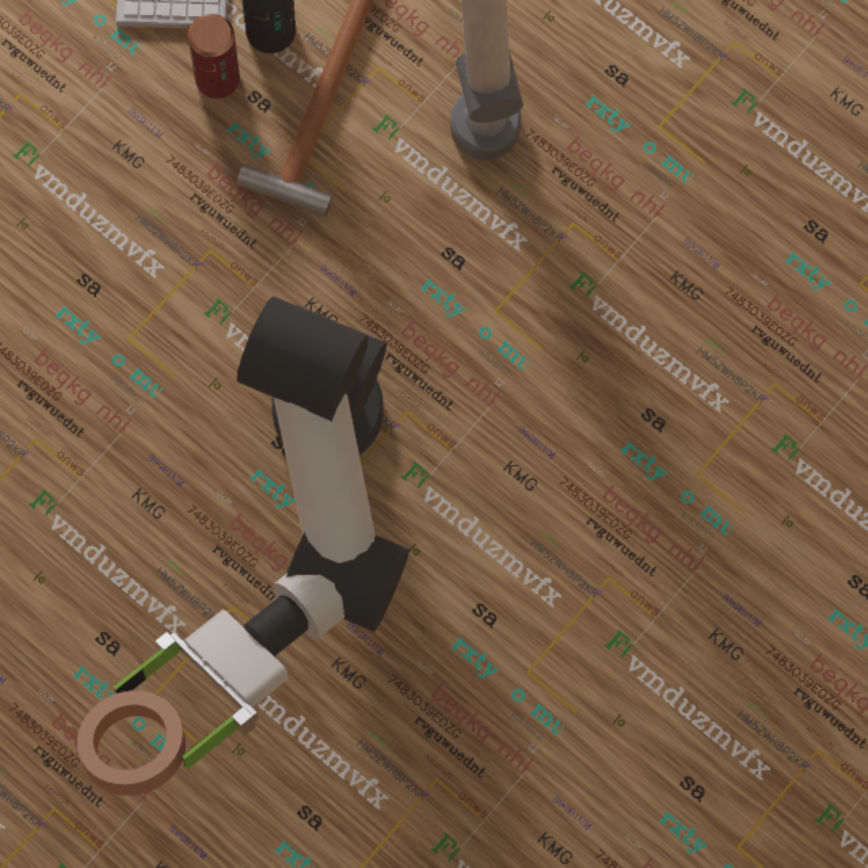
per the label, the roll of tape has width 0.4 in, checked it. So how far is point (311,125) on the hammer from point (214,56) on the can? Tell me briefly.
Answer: ~0.5 ft
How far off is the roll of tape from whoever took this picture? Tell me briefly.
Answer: About 9.7 ft from the camera.
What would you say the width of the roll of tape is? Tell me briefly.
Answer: It looks closer to 0.4 ft, so I'd double-check that 0.4 in.
